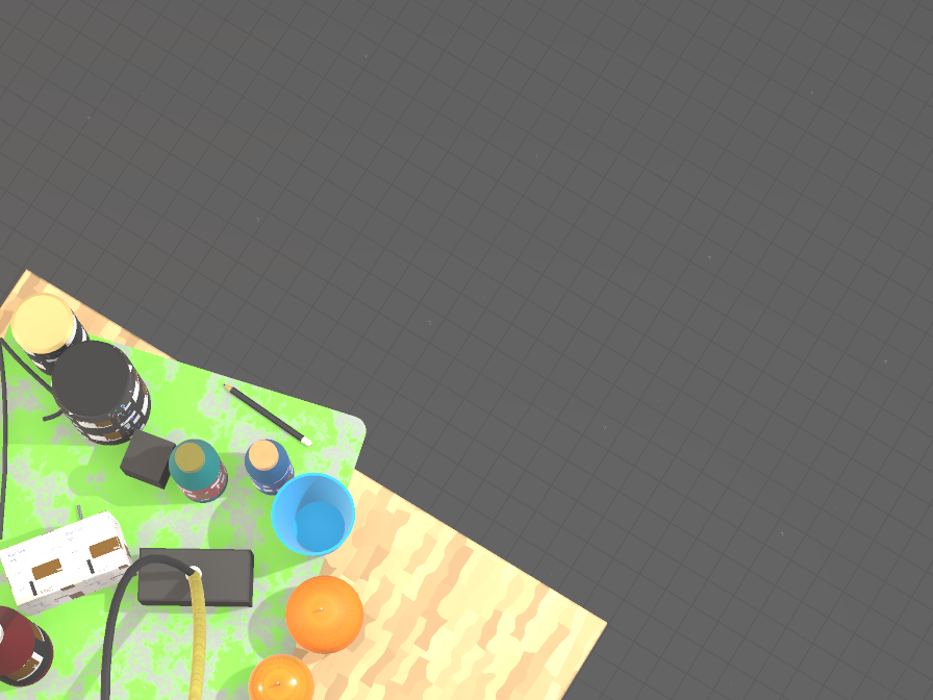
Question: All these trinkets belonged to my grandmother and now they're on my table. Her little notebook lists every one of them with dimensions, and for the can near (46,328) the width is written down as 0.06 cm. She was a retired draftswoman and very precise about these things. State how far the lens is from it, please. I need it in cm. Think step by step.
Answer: 0.06 cm can't be right, so I'll go by the picture.
Actual size ≈ 6.4 cm
Edge pixels: (23, 348), (71, 310)
Size in the image = √((71 − 23)² + (348 − 310)²) = 61 px
Focal length ≈ 2570 px
Distance from the camera = focal length × actual size ÷ size in the image = 2570 × 6.4 ÷ 61 = 269.6 cm
